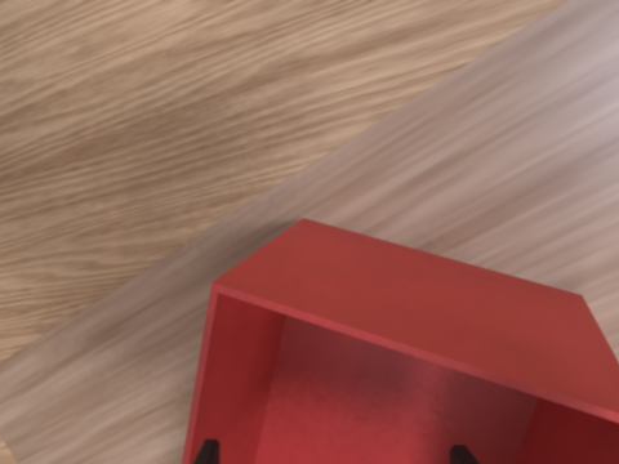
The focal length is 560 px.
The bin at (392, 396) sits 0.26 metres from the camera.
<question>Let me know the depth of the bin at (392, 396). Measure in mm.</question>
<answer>260 mm.</answer>
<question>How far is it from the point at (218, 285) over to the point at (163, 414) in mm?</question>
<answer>171 mm.</answer>
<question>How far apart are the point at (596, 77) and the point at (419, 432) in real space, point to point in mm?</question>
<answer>167 mm.</answer>
